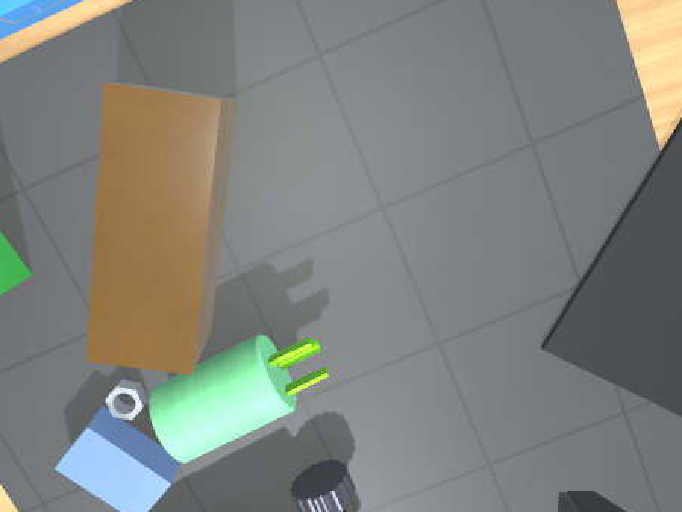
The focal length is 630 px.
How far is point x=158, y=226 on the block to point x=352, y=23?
Close to 9.6cm.
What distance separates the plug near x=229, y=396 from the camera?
Somewhere near 21.5cm.
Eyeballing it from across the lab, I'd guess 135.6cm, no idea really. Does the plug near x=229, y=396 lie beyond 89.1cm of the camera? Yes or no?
no
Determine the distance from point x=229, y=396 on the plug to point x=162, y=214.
Straight line: 6.7cm.
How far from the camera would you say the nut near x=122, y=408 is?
Looks like 24.5cm.
